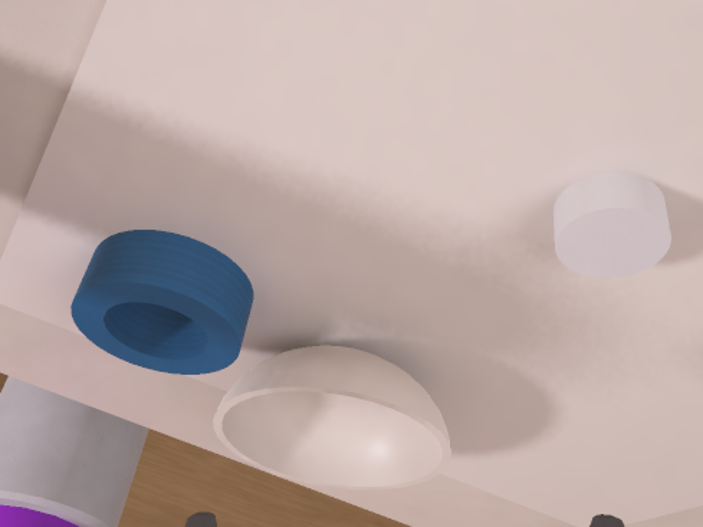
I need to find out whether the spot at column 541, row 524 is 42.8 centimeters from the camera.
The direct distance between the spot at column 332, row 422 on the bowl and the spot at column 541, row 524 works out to 15.4 centimeters.
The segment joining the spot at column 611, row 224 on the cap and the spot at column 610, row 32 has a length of 4.6 centimeters.
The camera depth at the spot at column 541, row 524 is 37 centimeters.
